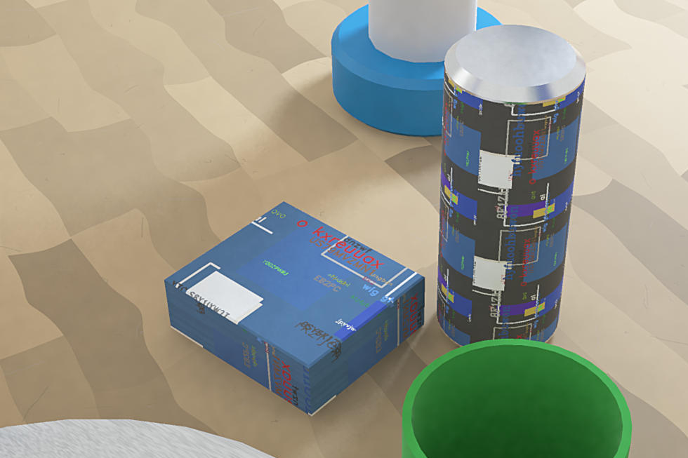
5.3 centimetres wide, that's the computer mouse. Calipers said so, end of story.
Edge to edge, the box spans 8.7 centimetres.
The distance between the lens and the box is 53.3 centimetres.
